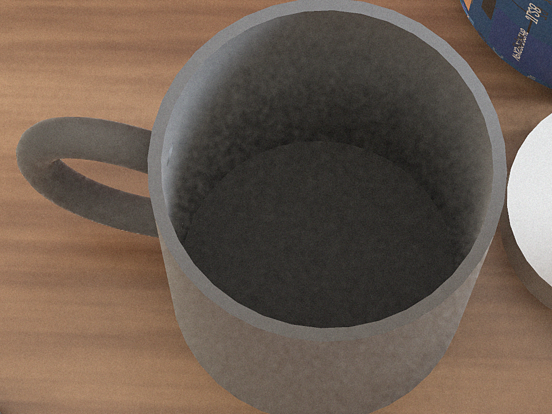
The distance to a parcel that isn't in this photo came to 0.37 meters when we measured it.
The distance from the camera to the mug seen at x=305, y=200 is 0.55 meters.
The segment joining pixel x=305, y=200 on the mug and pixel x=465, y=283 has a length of 0.11 meters.
